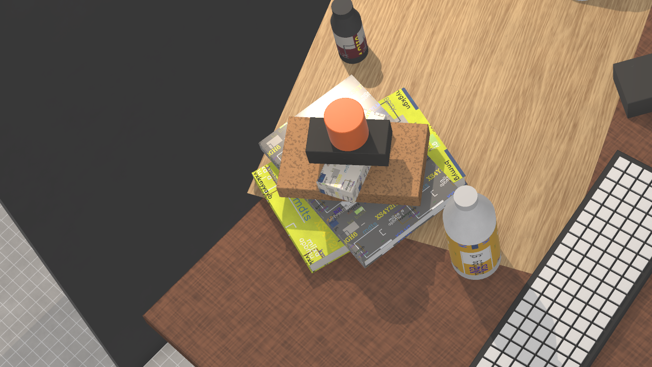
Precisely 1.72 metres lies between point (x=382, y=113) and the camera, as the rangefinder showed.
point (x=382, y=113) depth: 1.72 metres.
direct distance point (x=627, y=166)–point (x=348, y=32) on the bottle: 0.32 metres.
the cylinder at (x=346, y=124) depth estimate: 1.65 metres.
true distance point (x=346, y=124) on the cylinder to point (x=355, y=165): 0.06 metres.
